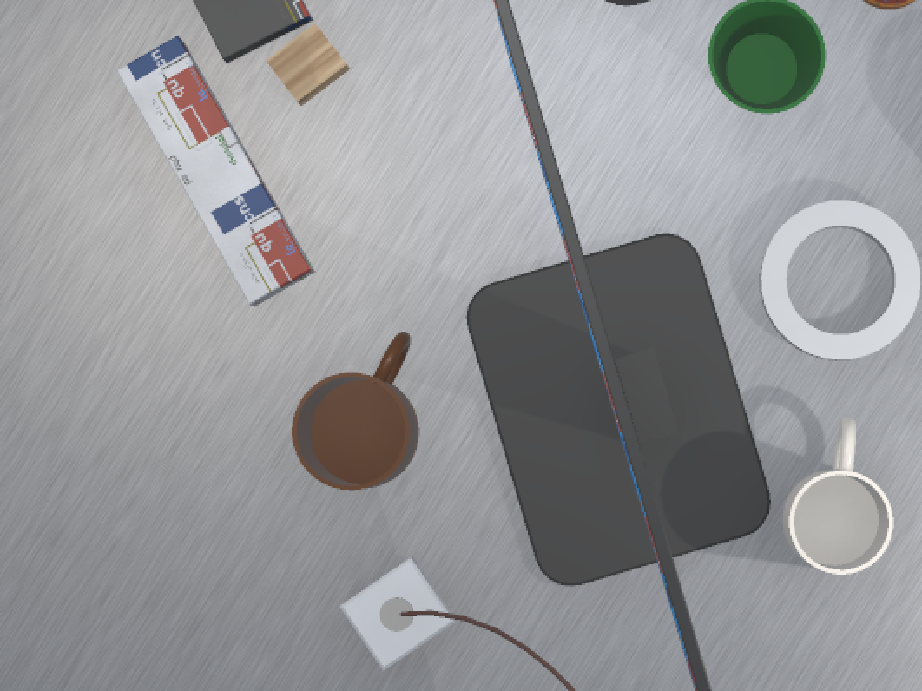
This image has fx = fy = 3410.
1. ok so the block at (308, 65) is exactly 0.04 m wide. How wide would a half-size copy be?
0.02 m
